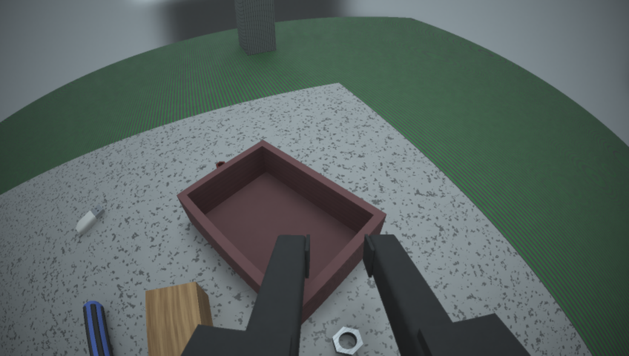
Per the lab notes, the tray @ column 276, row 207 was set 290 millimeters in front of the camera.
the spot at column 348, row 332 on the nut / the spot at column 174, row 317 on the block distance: 139 millimeters.
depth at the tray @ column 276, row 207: 290 millimeters.
